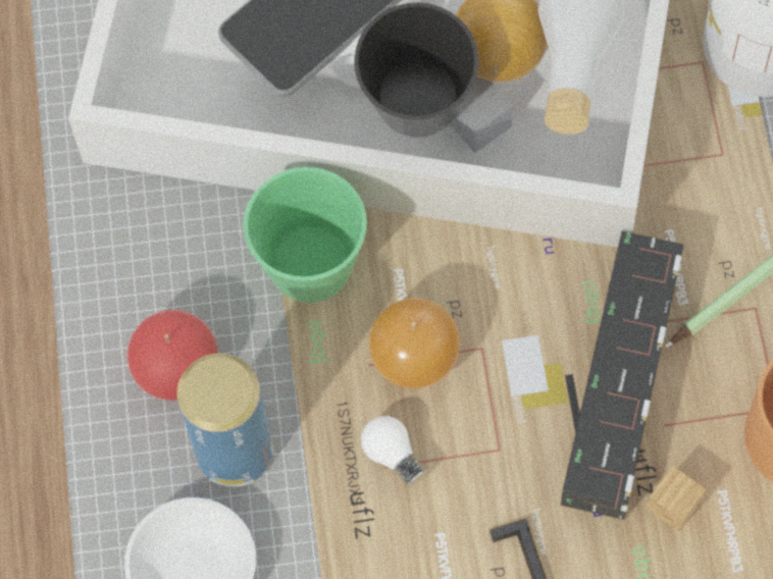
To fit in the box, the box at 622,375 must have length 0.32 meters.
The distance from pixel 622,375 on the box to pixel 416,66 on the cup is 0.27 meters.
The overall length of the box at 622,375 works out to 0.2 meters.
